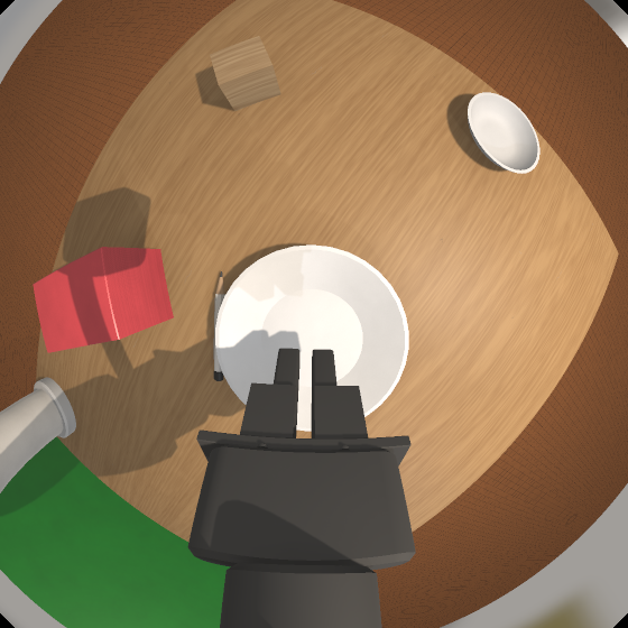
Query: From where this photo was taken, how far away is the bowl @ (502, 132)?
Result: 167 millimetres
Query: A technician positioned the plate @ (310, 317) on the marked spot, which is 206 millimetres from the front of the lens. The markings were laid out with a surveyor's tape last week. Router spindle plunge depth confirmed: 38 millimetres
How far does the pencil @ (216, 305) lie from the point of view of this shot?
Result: 203 millimetres
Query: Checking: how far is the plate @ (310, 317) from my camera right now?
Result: 206 millimetres
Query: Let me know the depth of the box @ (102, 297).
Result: 138 millimetres
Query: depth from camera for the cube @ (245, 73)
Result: 136 millimetres
